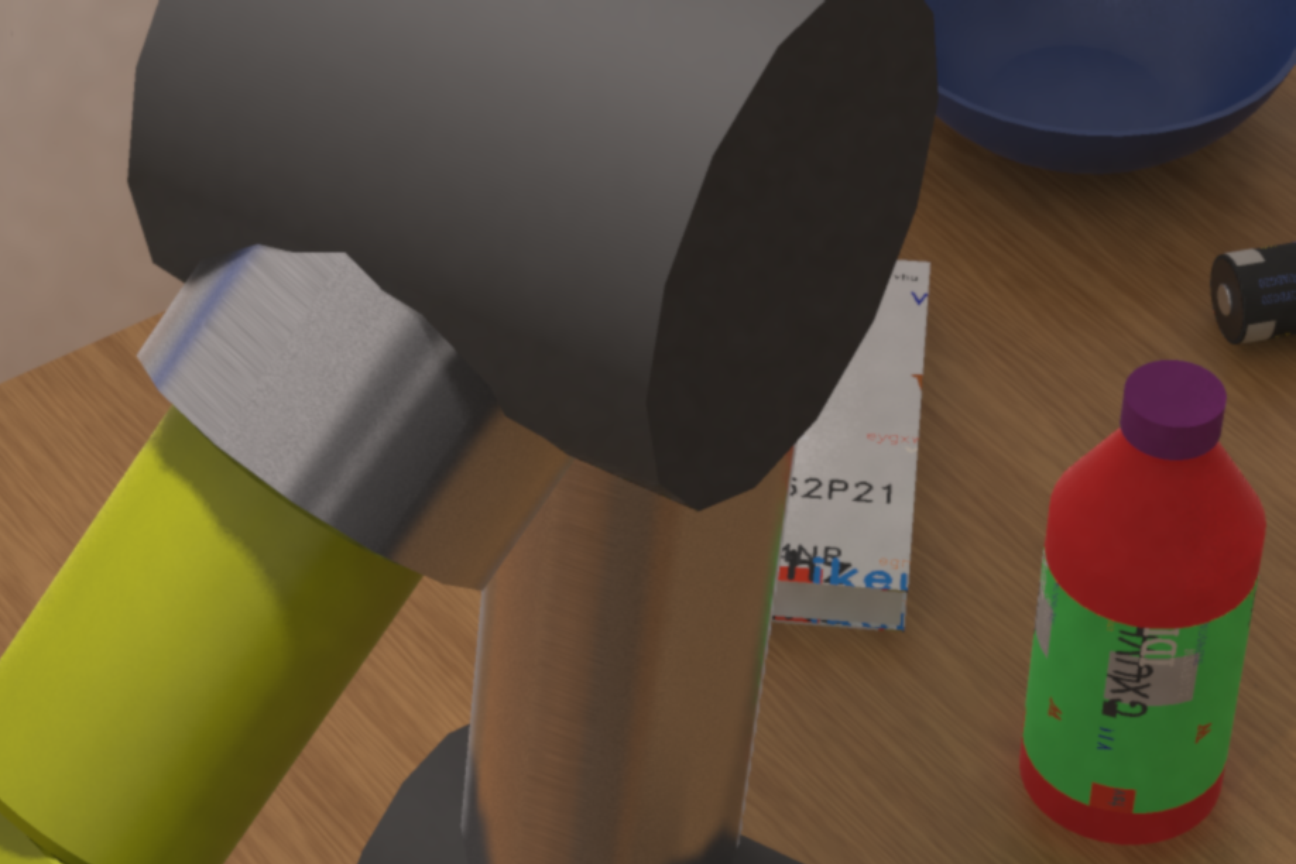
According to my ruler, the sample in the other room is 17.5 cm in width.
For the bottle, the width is 6.4 cm.
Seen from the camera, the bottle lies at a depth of 115.1 cm.
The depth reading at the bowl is 150.6 cm.
